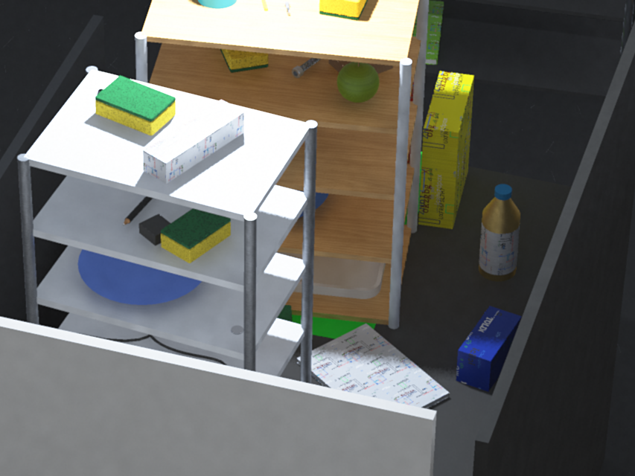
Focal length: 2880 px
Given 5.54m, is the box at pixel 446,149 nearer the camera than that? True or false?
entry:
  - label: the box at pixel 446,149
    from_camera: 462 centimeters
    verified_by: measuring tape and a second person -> True.
